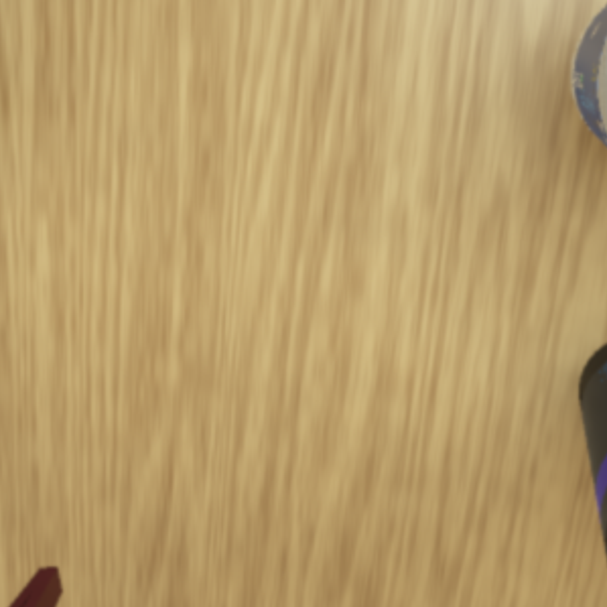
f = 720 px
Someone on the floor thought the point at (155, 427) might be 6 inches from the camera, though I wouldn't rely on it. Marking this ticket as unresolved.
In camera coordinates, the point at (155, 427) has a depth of 12.9 inches.
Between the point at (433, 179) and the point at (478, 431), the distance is 3.9 inches.
